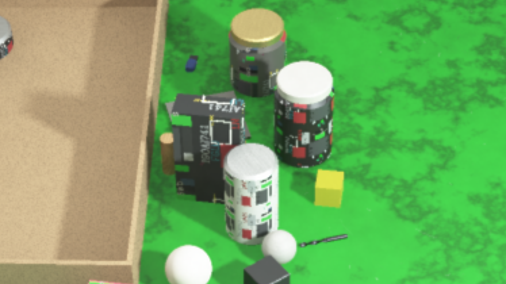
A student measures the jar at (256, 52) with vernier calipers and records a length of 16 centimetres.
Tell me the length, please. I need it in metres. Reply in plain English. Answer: No need to estimate: it's 0.16 m.
